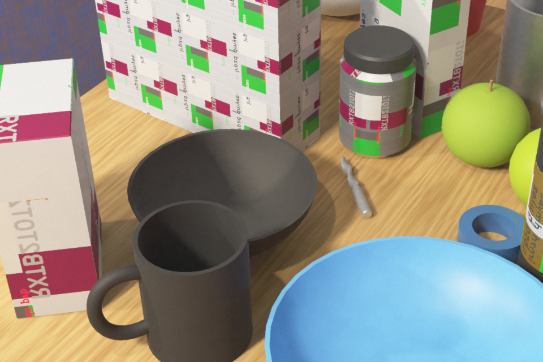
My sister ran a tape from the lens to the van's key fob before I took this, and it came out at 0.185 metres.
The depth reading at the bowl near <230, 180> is 0.793 metres.
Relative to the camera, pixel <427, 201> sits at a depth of 0.783 metres.
